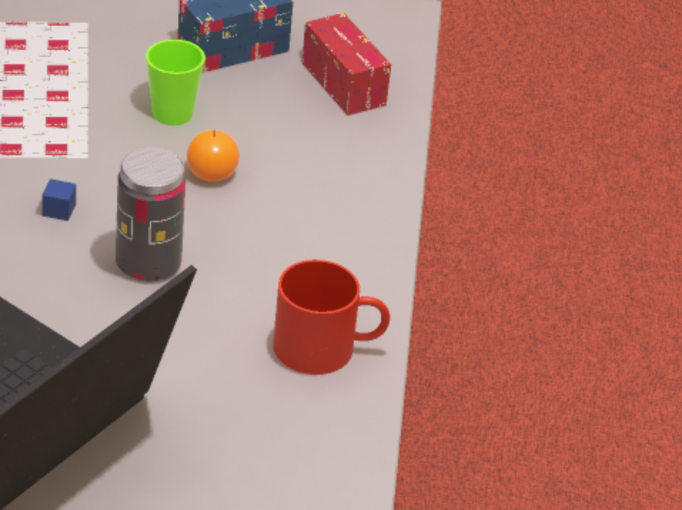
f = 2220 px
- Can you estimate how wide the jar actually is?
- 8 centimetres
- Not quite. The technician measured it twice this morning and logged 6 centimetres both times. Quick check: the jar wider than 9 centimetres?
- no
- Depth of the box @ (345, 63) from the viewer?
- 225 centimetres
